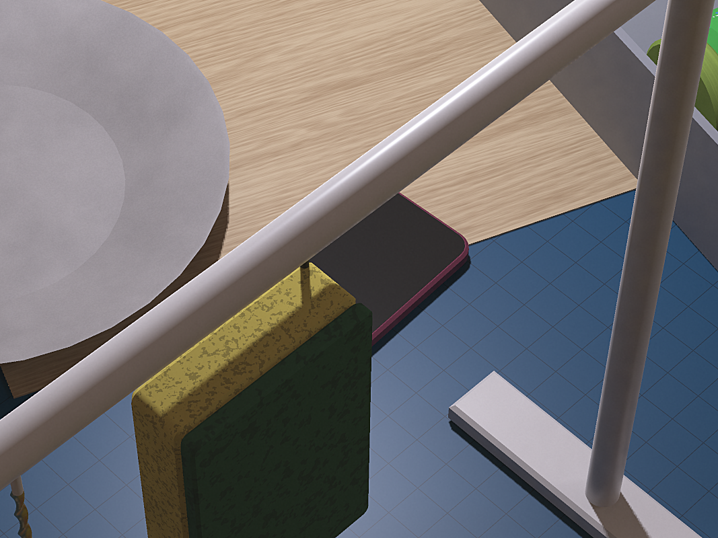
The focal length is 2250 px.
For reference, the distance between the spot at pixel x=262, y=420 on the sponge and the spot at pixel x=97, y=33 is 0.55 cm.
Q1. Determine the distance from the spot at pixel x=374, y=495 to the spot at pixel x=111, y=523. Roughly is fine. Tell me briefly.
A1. Somewhere around 0.12 m.

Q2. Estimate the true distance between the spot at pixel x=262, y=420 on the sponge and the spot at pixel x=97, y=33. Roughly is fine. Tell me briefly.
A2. I think there's been a mix-up: it looks like 0.55 m, not 0.55 cm.

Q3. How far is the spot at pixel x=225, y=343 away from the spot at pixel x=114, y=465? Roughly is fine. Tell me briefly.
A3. Around 0.38 m, point to point.

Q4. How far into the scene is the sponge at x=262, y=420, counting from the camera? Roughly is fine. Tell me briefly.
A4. Roughly 0.65 m from the viewpoint.

